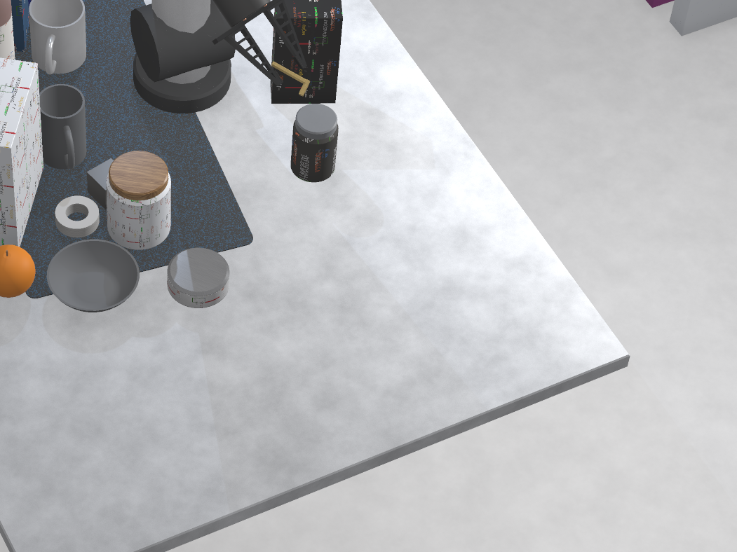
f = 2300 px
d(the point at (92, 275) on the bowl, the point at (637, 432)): 137 cm
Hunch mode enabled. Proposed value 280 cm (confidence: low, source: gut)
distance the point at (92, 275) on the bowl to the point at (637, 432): 137 cm
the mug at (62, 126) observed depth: 320 cm
